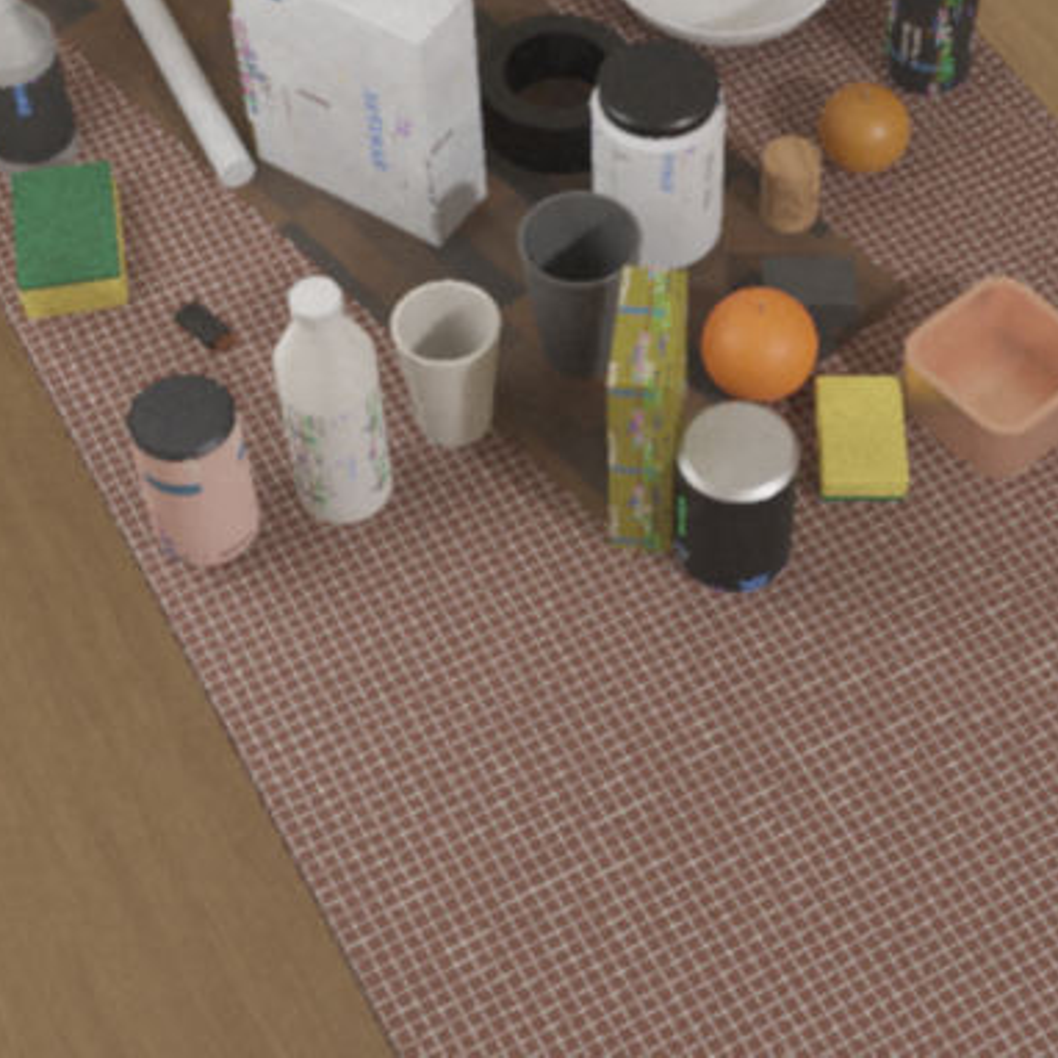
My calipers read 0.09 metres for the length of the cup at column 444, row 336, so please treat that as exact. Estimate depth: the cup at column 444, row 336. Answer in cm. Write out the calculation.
Real size: about 9.0 cm (as stated)
Edge pixels: (444, 283), (444, 444)
Size in the image = 444 - 283 = 161 px
Focal length: about 2640 px
Depth = focal length * real size / size in the image = 2640 * 9.0 / 161 = 147.6 cm
